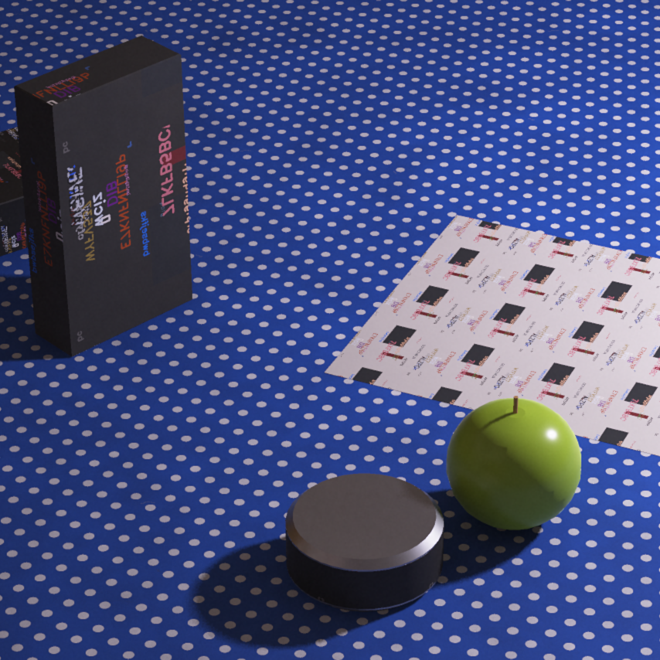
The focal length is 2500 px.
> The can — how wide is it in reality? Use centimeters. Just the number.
8
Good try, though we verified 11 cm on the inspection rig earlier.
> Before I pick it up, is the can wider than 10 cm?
Yes
